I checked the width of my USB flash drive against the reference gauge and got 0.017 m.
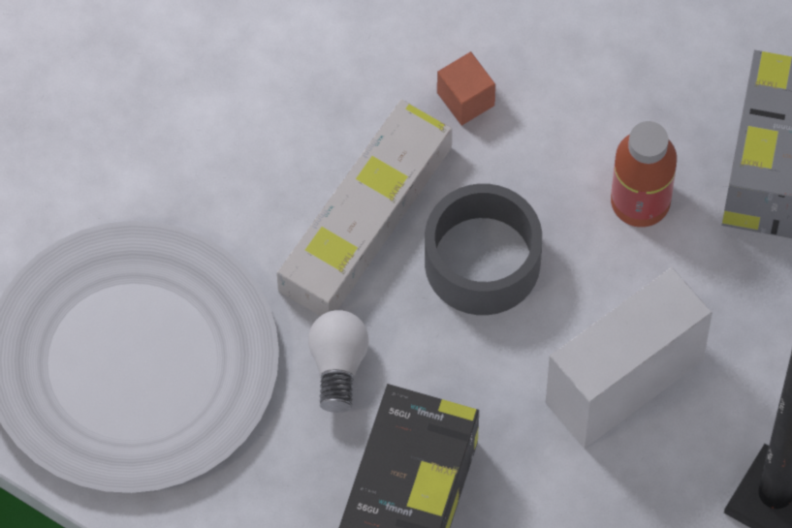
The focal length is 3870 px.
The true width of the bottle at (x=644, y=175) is 0.05 m.
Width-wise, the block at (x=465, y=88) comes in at 0.04 m.
